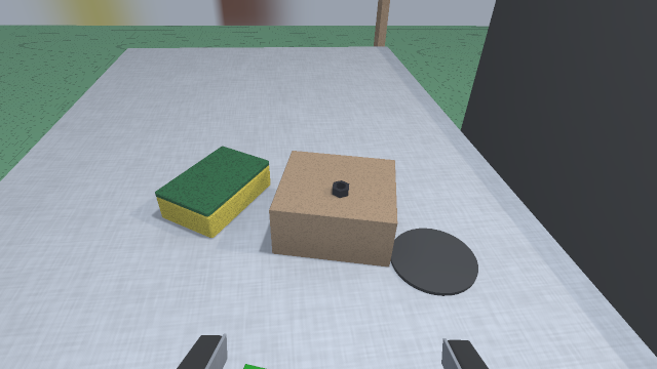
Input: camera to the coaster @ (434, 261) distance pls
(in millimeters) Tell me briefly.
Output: Depth: 376 mm.
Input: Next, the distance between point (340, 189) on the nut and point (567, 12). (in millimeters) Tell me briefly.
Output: Close to 673 mm.
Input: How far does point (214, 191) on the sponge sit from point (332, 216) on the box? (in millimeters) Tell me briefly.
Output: Looks like 142 mm.
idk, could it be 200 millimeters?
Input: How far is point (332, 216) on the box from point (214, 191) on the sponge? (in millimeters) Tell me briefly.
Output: 142 mm
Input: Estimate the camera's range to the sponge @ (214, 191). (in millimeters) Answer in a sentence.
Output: I'd say 403 mm.
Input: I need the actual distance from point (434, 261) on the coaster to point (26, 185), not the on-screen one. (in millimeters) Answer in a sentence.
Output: It's about 490 mm.
